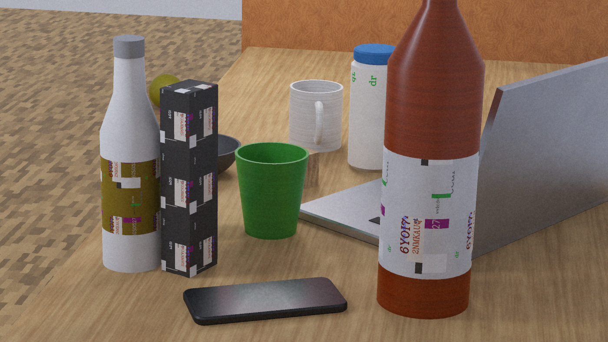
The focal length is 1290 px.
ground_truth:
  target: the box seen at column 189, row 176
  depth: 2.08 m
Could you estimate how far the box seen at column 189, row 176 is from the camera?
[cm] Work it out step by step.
Distance ≈ 208.0 cm (from the question)
There's nothing to calculate: the depth is 208.0 cm.
